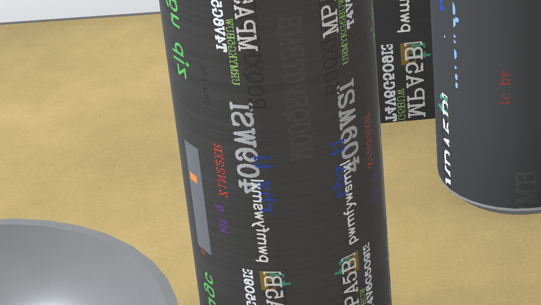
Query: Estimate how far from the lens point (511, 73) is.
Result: 495 mm
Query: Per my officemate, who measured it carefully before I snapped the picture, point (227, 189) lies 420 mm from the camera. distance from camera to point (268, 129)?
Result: 407 mm
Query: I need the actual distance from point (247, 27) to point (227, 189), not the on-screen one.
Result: 47 mm
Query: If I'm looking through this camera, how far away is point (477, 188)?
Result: 520 mm
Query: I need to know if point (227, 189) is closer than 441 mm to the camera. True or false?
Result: true
